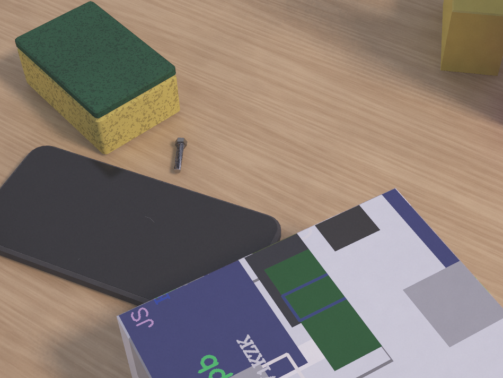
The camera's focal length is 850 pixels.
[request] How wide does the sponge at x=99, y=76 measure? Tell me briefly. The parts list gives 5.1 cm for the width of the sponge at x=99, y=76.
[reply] 5.1 cm wide.
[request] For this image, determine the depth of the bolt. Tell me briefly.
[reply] The depth is 38.1 cm.
